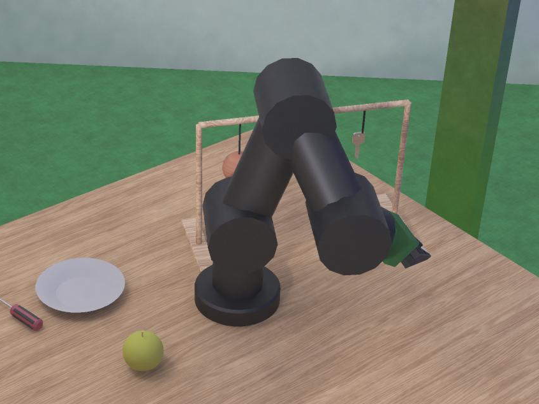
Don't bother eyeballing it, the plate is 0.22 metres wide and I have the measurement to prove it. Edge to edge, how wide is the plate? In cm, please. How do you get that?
Real span = 22.0 cm, as given
No estimate is needed, so the answer is 22.0 cm.
